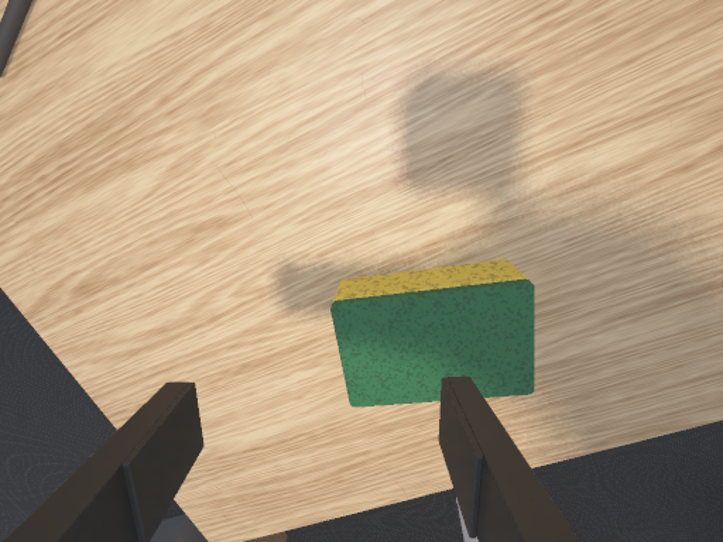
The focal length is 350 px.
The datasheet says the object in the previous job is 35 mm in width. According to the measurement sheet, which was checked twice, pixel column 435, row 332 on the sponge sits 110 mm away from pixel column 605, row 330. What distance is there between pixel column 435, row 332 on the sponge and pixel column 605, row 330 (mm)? 110 mm
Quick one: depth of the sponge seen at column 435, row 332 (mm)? 169 mm
